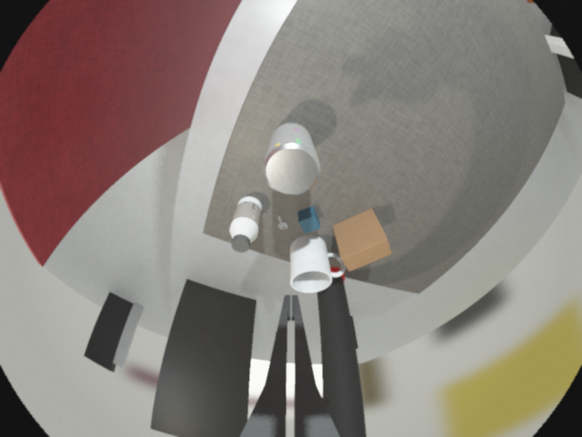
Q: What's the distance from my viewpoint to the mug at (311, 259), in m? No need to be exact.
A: 0.4 m
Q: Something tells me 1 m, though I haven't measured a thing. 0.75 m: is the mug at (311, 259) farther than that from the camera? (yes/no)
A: no
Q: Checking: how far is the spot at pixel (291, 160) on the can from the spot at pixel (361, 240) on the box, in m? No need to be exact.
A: 0.22 m
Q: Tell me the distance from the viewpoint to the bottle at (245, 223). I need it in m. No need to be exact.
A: 0.33 m
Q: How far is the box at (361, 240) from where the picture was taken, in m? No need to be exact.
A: 0.36 m
